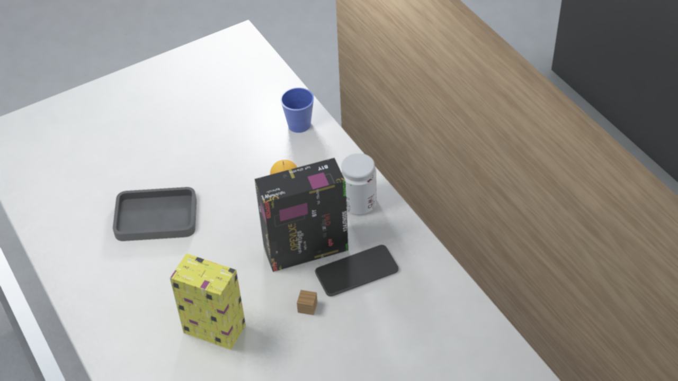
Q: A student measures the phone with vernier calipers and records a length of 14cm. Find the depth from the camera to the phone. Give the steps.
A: Actual size ~ 14.0 cm (from the question)
Edges: (320, 283), (392, 257)
Size in the image = sqrt((392 - 320)**2 + (283 - 257)**2) = 77 px
Focal length ~ 1070 px
Distance = focal length * actual size / size in the image = 1070 * 14.0 / 77 = 194.5 cm
